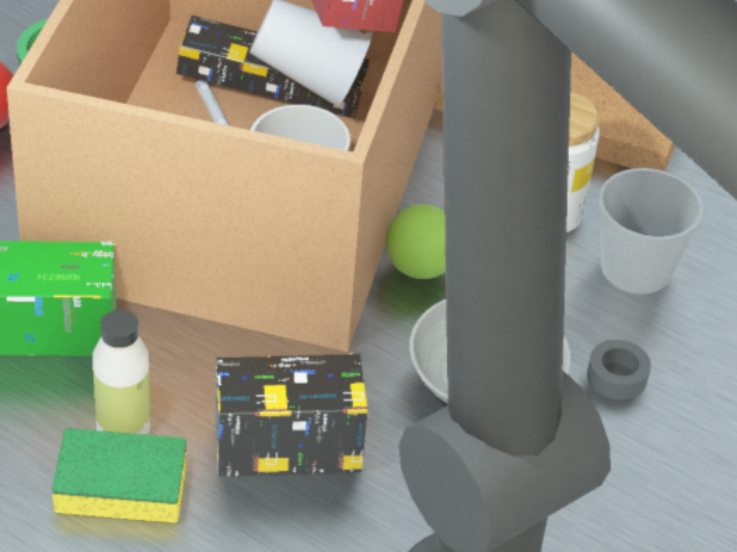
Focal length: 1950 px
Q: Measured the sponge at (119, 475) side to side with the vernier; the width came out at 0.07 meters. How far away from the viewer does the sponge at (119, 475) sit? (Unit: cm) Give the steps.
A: Physical size ≈ 7.0 cm (your figure)
Opposite edges: (115, 516), (122, 433)
Size in the image = √((122 - 115)² + (516 - 433)²) = 83 px
Distance from the camera = focal length · physical size / size in the image = 1950 · 7.0 / 83 = 164.5 cm
